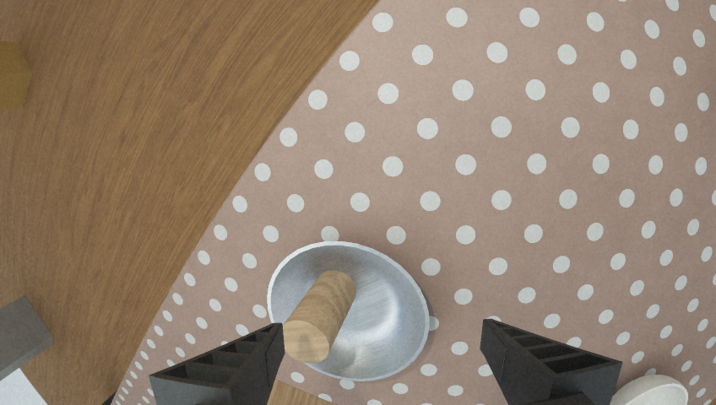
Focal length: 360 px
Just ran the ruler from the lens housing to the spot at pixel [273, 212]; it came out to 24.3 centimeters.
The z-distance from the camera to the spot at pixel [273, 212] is 24.3 centimeters.
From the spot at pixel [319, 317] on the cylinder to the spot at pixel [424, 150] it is 11.4 centimeters.
